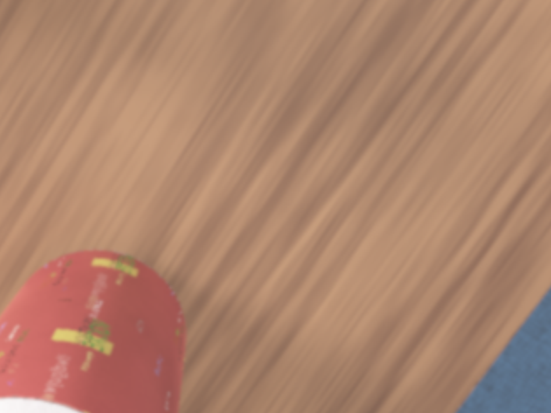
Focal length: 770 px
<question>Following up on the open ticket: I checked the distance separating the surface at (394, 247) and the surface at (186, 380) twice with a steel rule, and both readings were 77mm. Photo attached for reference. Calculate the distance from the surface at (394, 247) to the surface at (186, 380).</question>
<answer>You said it's 77mm.</answer>
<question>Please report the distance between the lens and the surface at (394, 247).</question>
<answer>The depth is 238mm.</answer>
